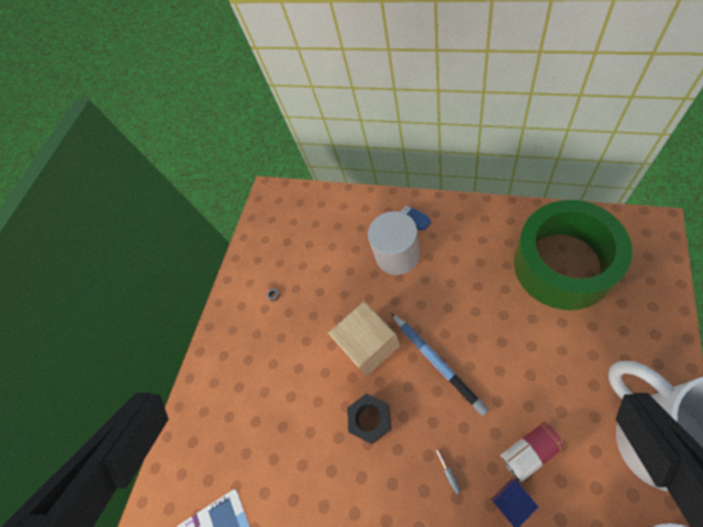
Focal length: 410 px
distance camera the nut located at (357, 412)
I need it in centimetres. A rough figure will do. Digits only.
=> 40
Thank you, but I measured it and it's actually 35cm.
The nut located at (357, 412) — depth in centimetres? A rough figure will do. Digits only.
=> 35
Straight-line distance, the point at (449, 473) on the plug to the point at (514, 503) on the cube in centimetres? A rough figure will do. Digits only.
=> 5
